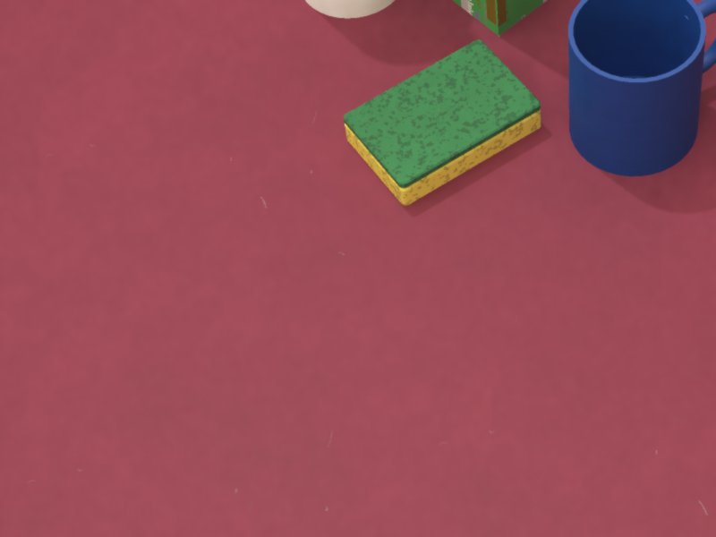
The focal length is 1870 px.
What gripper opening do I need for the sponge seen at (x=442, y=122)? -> 7.3 cm
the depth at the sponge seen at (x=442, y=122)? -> 118.9 cm
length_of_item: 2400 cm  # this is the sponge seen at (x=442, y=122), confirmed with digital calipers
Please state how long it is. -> About 11.1 cm, going by the photo. Is 2400 cm a typo?
